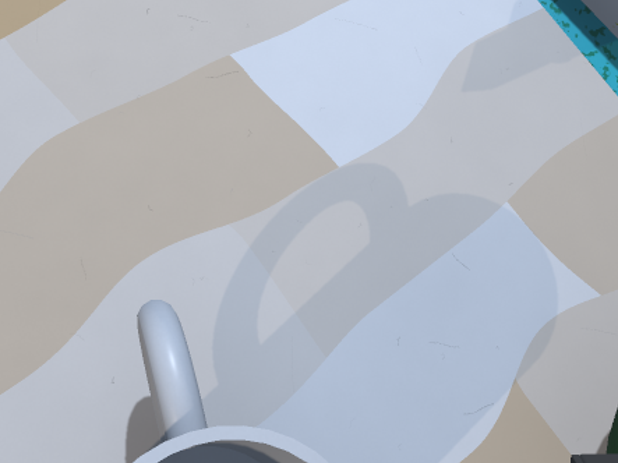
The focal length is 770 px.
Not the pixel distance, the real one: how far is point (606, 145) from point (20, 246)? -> about 22.7 cm
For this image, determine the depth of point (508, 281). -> about 28.4 cm
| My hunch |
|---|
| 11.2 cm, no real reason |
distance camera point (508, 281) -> about 28.4 cm
